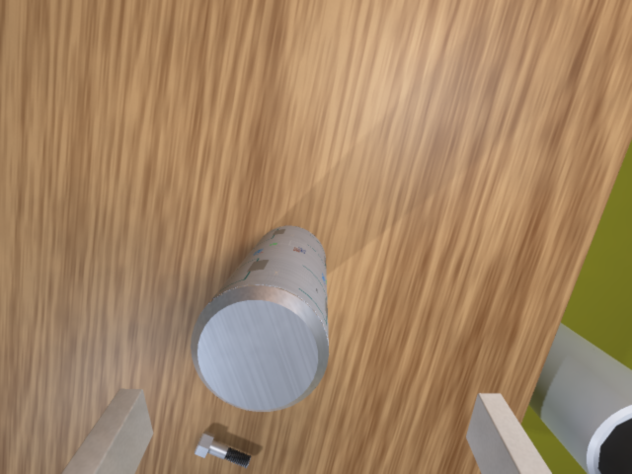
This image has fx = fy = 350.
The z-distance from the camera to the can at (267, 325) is 128 millimeters.
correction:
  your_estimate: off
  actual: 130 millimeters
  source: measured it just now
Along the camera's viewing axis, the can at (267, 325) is 130 millimeters out.
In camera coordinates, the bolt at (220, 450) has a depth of 288 millimeters.
